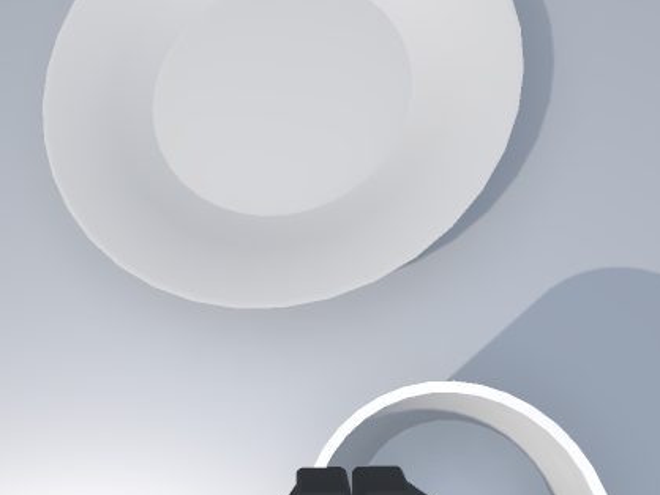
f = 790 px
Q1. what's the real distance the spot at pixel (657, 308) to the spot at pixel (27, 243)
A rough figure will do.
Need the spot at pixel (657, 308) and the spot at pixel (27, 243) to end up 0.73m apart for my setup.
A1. 0.27m or so.

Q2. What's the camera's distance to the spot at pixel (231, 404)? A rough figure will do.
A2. The spot at pixel (231, 404) sits about 0.33m away.

